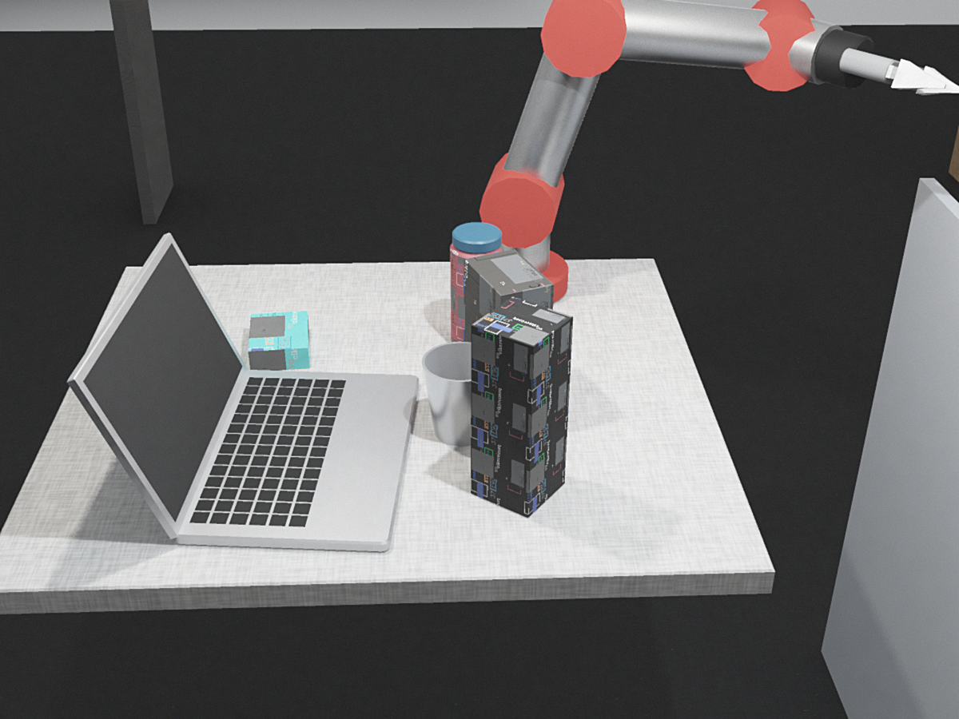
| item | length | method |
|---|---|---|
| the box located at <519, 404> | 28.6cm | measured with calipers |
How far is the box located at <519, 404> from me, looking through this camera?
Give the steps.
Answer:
Actual size = 28.6 cm (from the question)
Edge pixels: (512, 510), (523, 301)
Size in the image = √((523 − 512)² + (510 − 301)²) = 209 px
Focal length ≈ 1190 px
Depth = focal length × actual size / size in the image = 1190 × 28.6 / 209 = 162.8 cm
